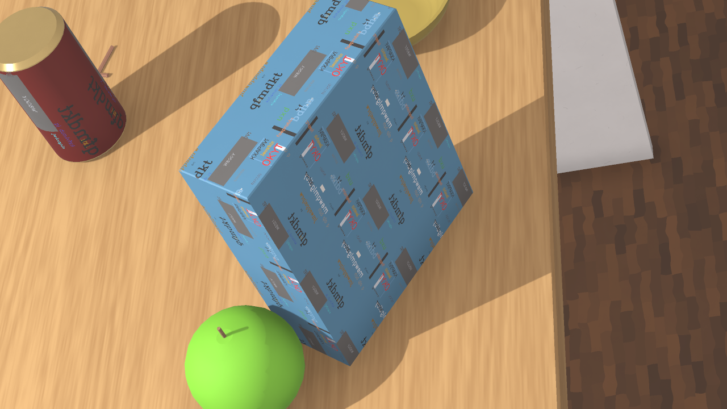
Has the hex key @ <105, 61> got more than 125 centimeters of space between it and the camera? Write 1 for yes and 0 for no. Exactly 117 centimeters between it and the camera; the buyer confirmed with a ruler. 0.
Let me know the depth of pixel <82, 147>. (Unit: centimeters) 110
